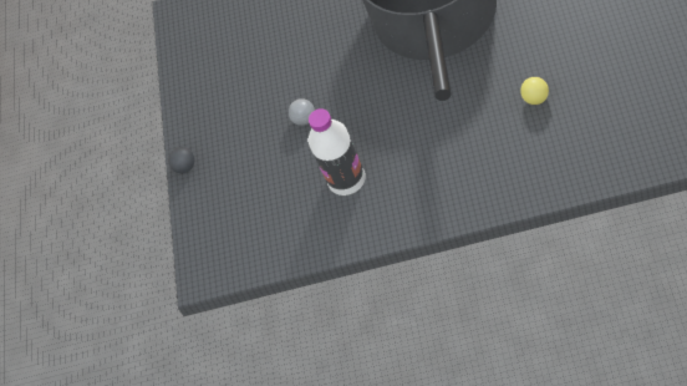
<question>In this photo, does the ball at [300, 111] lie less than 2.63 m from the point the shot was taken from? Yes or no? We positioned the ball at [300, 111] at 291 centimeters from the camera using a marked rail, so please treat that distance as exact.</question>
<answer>No</answer>
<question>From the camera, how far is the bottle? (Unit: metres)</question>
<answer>2.71</answer>
